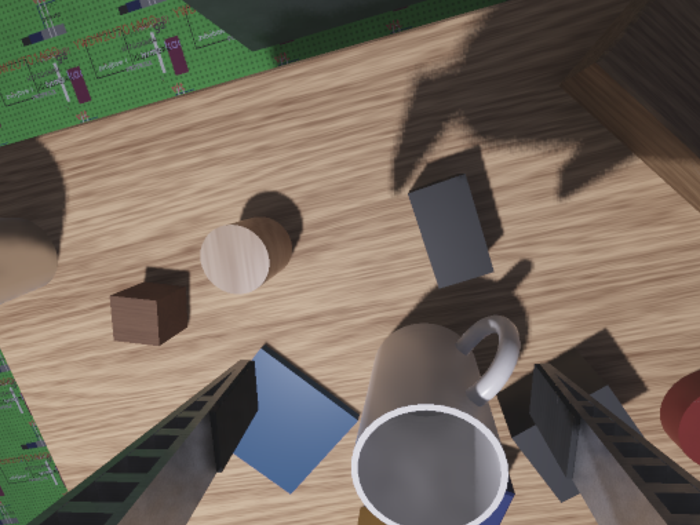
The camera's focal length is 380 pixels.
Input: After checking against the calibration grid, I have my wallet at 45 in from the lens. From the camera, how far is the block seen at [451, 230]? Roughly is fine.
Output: 8 in
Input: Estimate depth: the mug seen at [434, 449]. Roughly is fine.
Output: 9 in
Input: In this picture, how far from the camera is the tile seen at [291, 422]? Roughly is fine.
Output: 11 in
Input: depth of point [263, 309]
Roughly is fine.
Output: 11 in
